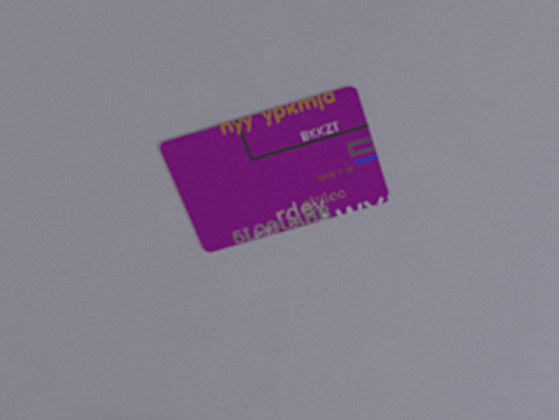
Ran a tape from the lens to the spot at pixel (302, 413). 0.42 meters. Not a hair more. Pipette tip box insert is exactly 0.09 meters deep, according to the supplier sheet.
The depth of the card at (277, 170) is 0.36 meters.
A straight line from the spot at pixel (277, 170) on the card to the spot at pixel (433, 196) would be 0.08 meters long.
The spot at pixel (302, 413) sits 0.42 meters from the camera.
